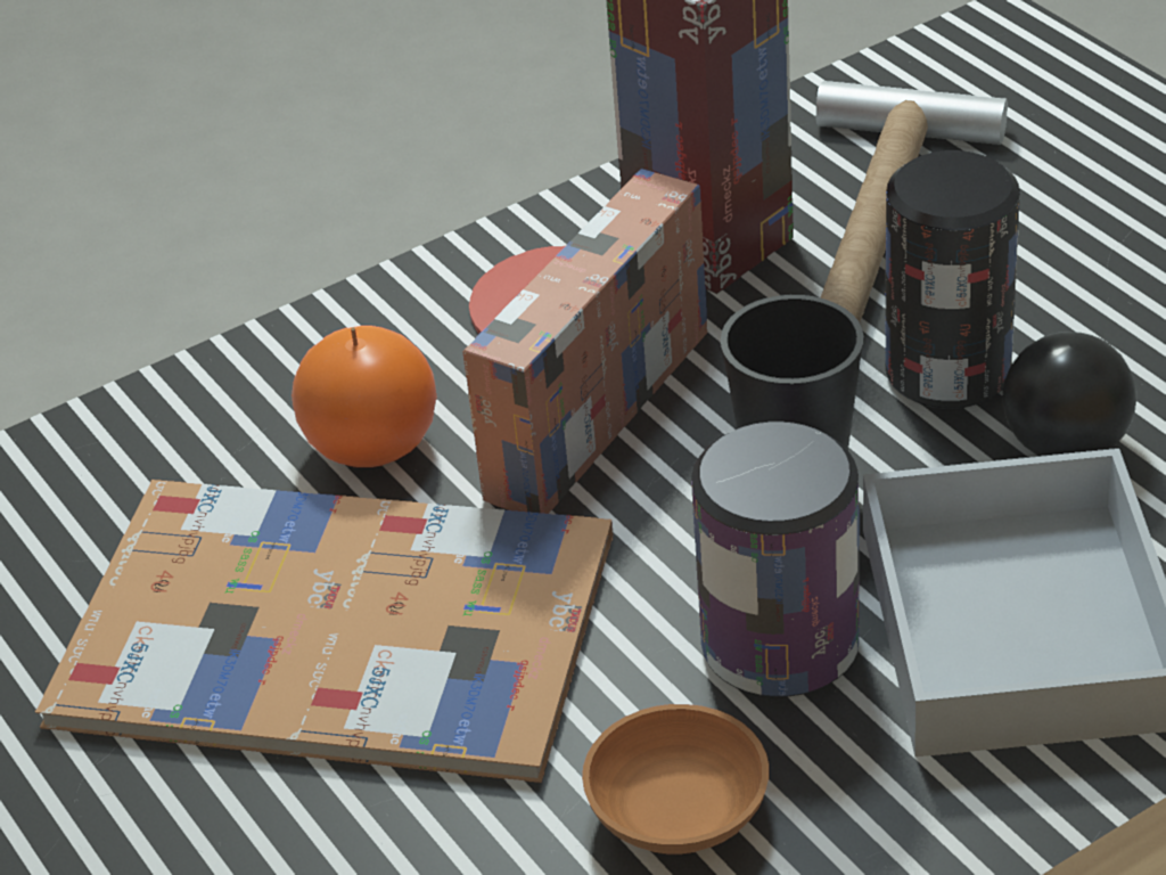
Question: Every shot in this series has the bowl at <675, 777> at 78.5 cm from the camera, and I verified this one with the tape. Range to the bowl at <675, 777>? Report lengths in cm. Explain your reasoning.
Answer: Depth = 78.5 cm (from the question)
No estimate is needed, so the answer is 78.5 cm.
